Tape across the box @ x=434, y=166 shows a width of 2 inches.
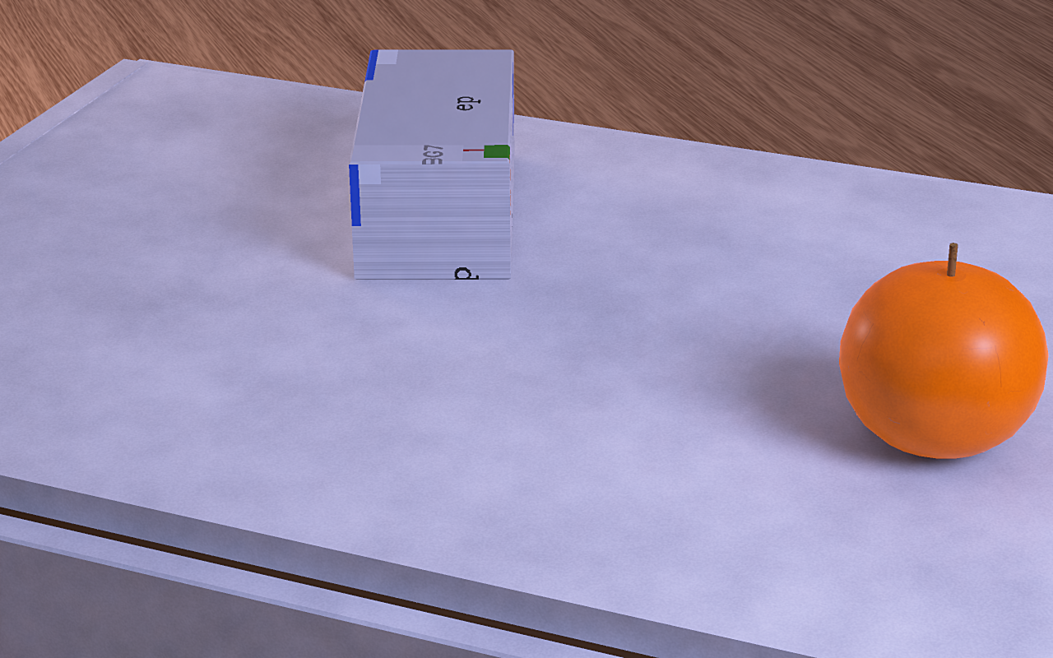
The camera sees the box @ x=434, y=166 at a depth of 27 inches.
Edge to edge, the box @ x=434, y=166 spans 2 inches.
